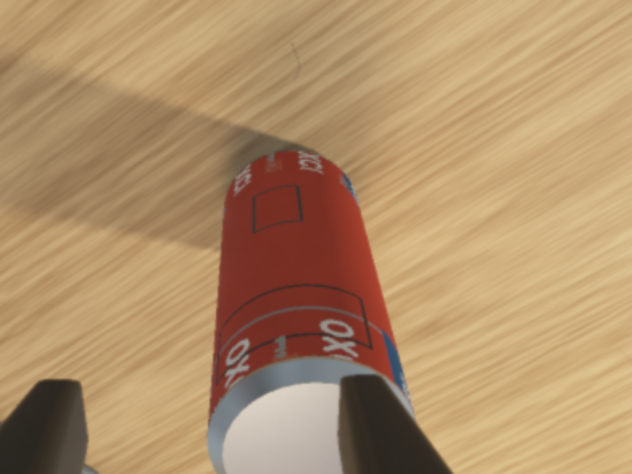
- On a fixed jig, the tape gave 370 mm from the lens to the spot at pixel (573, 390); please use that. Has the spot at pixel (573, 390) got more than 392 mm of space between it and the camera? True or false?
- False
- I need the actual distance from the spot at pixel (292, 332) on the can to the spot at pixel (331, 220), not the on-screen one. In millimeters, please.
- ~64 mm
